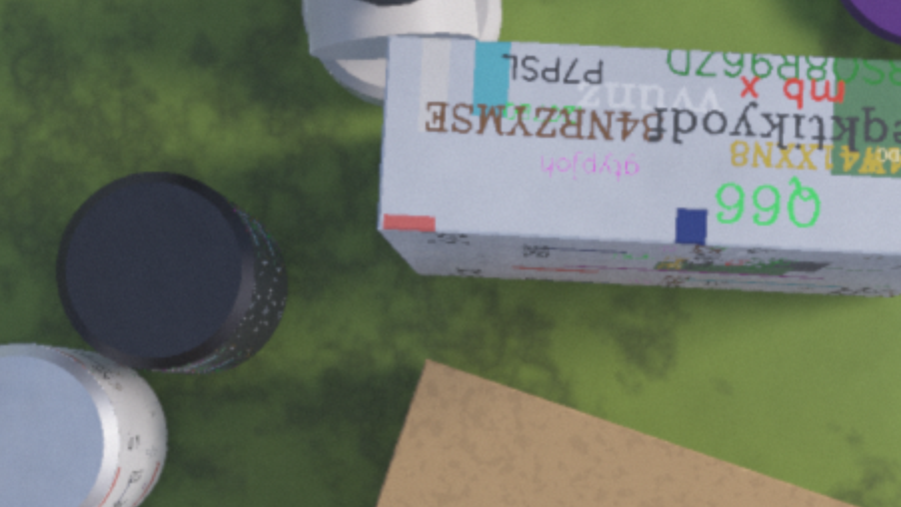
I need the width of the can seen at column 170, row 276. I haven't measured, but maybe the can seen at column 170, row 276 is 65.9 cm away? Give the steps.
Depth ≈ 87.6 cm
Endpoints: (163, 369), (181, 175)
Size in pixels = √((181 - 163)² + (369 - 175)²) = 195 px
Focal length ≈ 2660 px
Real size = depth · size in pixels / focal length = 87.6 · 195 / 2660 = 6.4 cm
